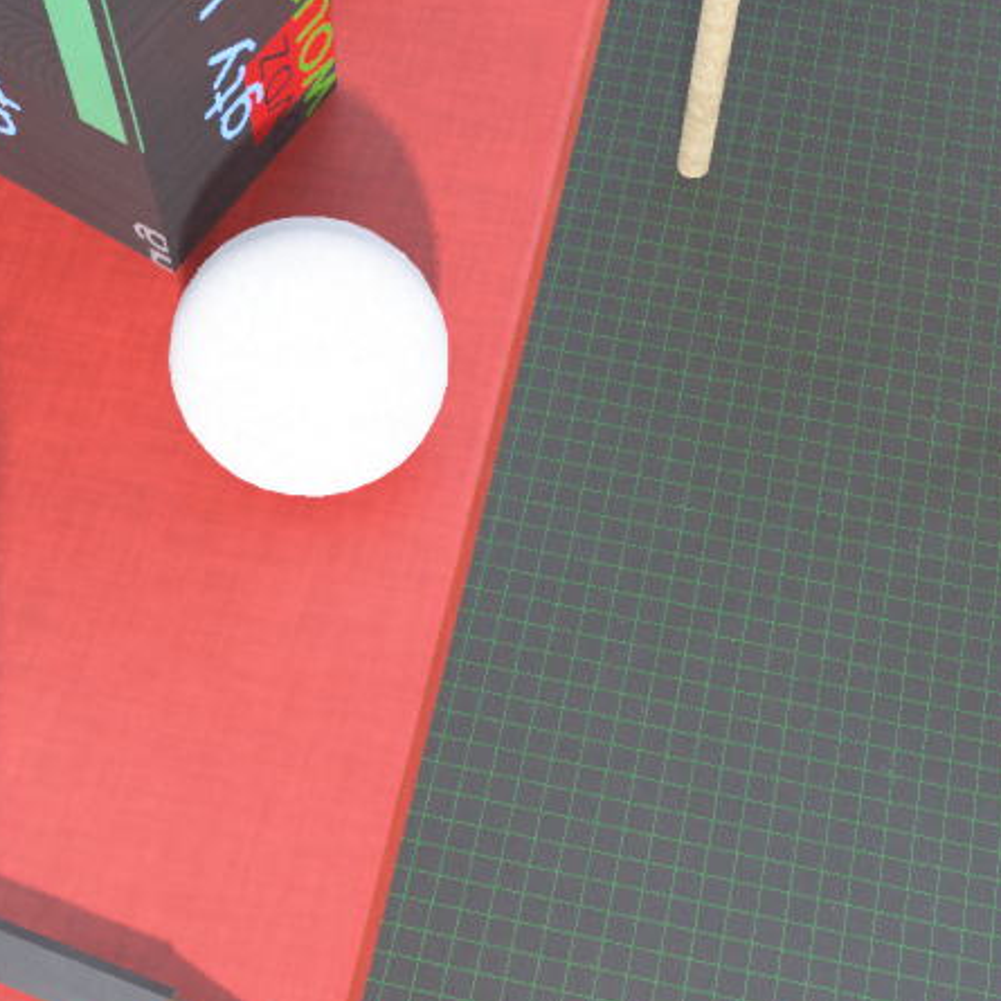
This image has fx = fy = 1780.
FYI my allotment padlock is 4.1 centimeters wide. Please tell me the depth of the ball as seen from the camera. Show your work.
Physical size ≈ 5.4 cm
Opposite edges: (169, 355), (446, 355)
Apparent size = 446 − 169 = 277 px
Distance from the camera = focal length × physical size ÷ apparent size = 1780 × 5.4 ÷ 277 = 34.7 cm
